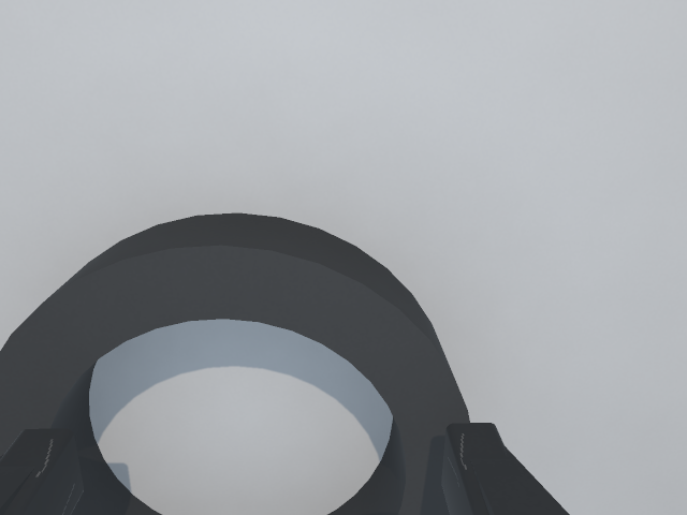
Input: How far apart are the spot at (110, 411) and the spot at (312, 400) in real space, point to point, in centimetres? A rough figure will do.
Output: roughly 5 cm
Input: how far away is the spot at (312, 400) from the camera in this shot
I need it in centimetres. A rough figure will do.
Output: roughly 15 cm
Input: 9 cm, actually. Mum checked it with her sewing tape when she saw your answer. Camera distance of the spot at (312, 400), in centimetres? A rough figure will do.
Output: 9 cm
